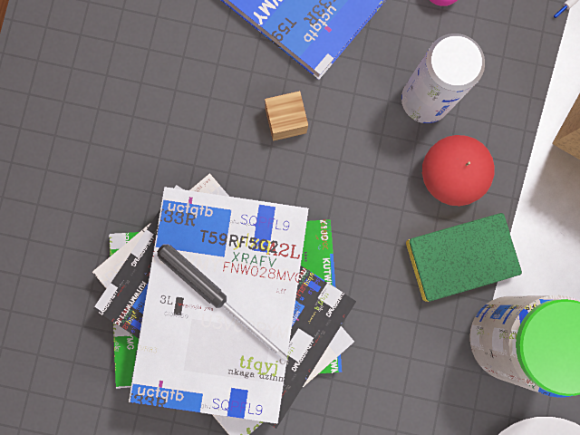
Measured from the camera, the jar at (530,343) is 63 centimetres away.
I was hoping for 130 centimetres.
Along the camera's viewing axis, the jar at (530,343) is 63 centimetres out.
